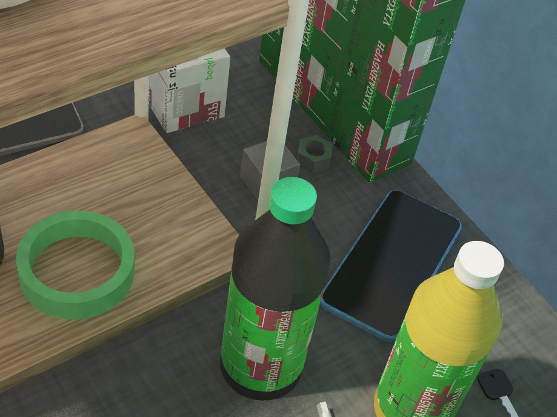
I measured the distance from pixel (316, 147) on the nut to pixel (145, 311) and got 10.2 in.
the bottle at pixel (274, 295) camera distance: 25.5 in
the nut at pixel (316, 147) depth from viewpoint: 37 in
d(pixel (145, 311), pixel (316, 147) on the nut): 10.2 in
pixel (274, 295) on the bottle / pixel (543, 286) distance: 27 in
